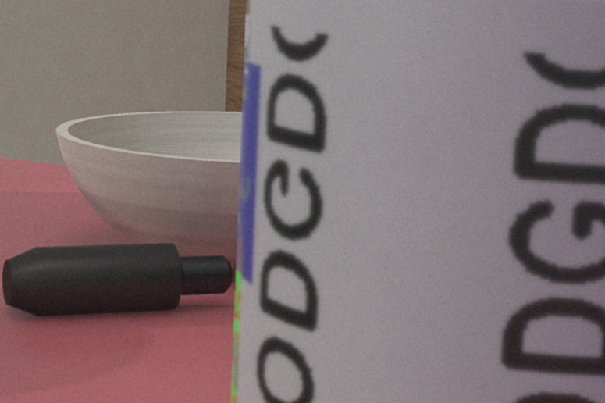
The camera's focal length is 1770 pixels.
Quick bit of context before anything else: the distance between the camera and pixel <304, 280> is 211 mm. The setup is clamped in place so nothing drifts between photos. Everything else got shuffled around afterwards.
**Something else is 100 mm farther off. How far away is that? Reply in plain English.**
That would be 311 mm.

